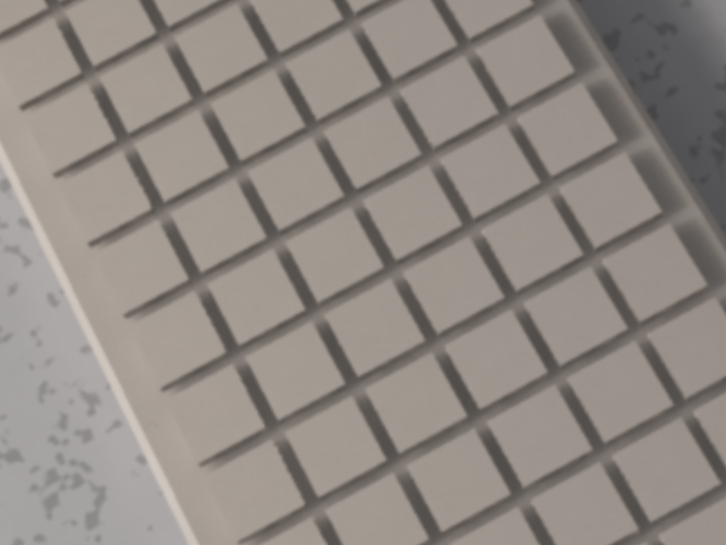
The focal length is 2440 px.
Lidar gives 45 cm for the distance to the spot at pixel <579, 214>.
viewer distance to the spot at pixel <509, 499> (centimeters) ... 44
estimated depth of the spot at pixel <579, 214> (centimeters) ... 45
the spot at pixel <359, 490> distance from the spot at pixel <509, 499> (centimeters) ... 3
